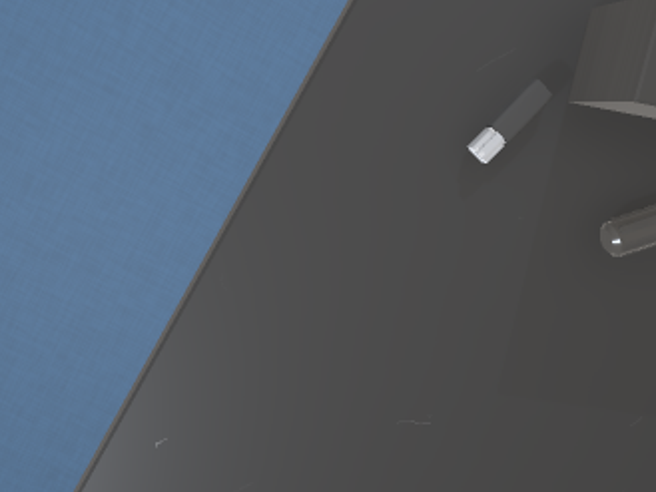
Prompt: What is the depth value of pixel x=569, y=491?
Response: 473 mm.

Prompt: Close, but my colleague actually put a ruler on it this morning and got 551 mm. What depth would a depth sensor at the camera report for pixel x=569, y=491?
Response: 551 mm.

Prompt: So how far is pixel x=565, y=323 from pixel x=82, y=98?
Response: 1135 mm.

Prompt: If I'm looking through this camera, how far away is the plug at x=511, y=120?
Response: 481 mm.

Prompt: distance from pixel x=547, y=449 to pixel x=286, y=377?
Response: 193 mm.

